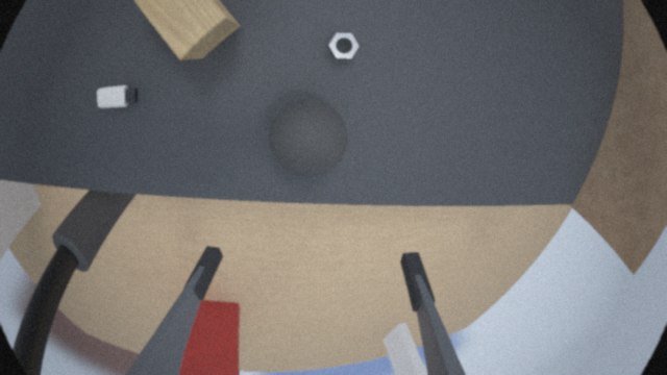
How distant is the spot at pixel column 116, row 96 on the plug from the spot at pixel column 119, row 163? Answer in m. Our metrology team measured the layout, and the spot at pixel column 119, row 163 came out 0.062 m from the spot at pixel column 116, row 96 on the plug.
That's given as 0.062 m.
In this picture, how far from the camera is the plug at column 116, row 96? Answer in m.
0.098 m from the camera.
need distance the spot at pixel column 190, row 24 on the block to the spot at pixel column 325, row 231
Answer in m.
I get 0.975 m.
